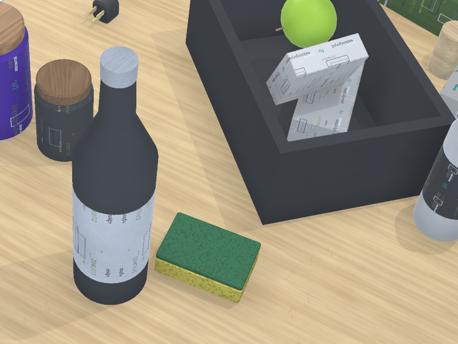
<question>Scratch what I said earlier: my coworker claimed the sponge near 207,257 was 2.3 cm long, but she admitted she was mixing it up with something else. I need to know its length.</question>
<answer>9.5 cm</answer>
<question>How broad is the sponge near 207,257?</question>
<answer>6.7 cm</answer>
